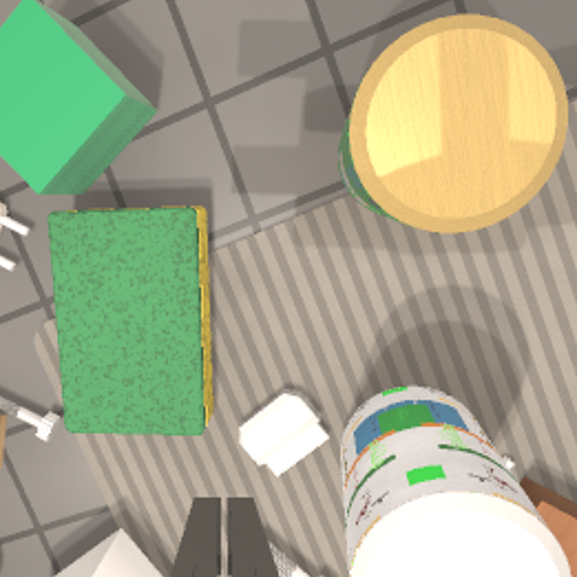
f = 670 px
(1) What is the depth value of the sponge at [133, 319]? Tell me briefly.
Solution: Roughly 29.3 centimeters from the viewpoint.
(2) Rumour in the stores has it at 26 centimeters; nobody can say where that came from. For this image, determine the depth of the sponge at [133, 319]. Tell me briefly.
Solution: Roughly 29.3 centimeters from the viewpoint.
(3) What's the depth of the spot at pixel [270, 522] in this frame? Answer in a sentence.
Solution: I'd say 33.5 centimeters.
